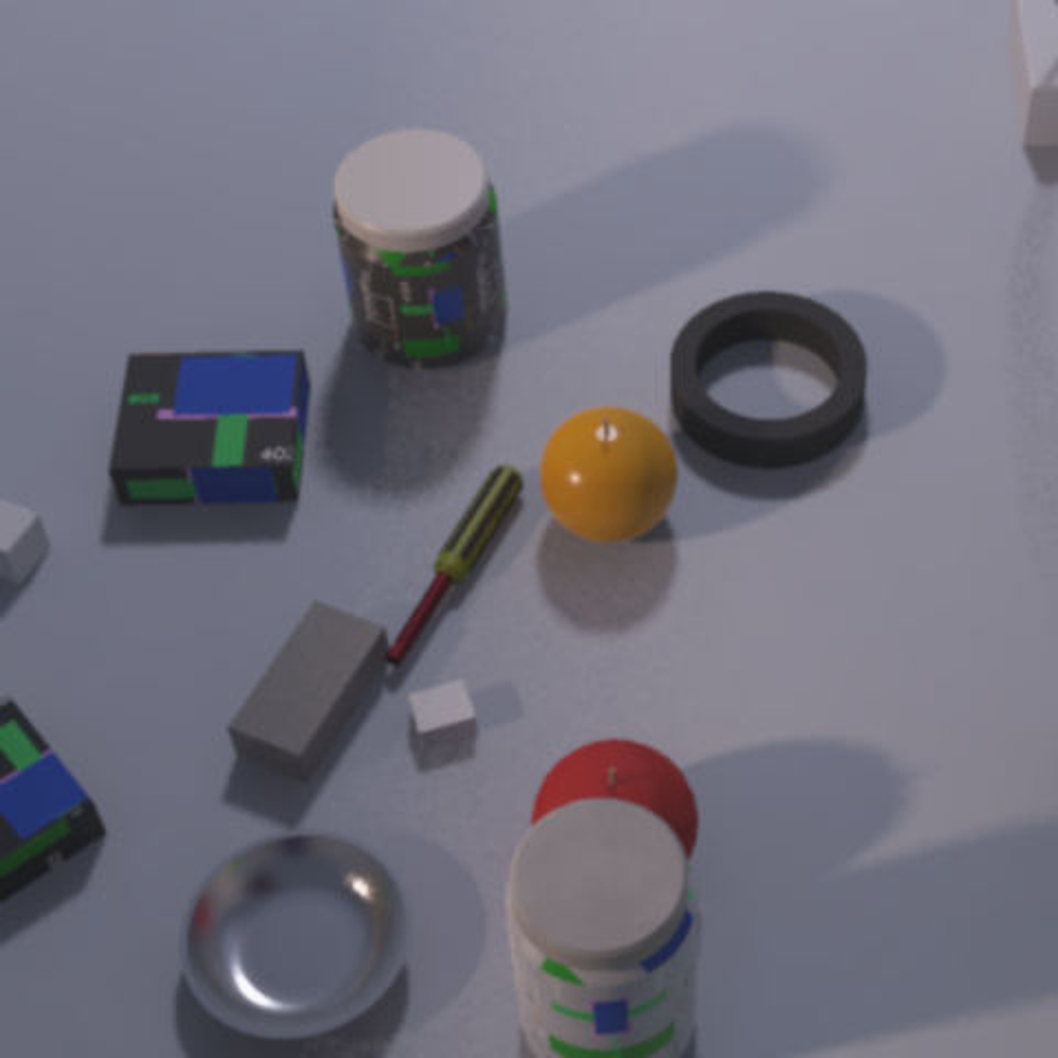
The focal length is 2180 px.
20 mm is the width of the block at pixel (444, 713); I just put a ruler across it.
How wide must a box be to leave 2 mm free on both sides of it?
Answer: 24 mm
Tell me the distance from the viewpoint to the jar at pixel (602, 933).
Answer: 624 mm
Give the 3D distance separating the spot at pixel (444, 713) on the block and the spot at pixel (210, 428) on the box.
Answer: 155 mm
